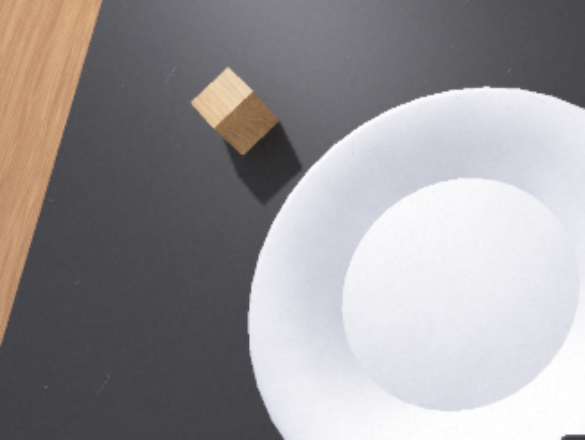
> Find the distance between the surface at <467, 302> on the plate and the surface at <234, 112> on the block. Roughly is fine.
That's roughly 15 centimeters.
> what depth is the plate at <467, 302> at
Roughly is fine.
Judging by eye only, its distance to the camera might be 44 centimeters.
Looks like 26 centimeters.
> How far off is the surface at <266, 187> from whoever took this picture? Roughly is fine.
34 centimeters.
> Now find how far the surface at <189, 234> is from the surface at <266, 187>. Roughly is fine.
Just about 5 centimeters.
